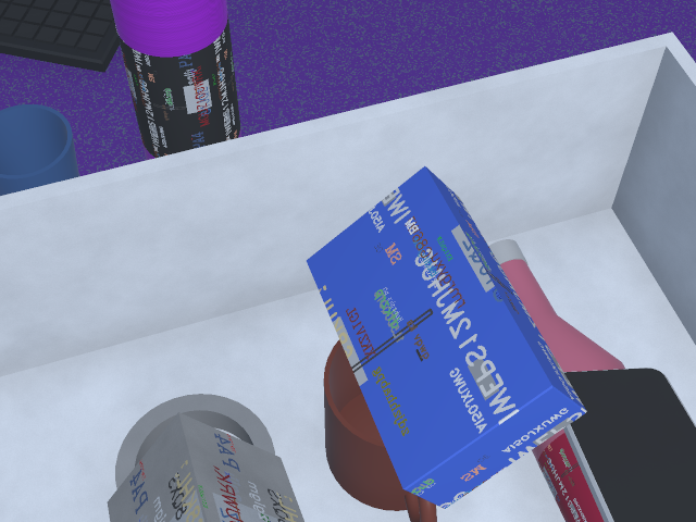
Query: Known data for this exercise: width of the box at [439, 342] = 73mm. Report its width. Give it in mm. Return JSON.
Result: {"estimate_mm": 73}
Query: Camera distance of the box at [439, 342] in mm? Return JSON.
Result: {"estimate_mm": 412}
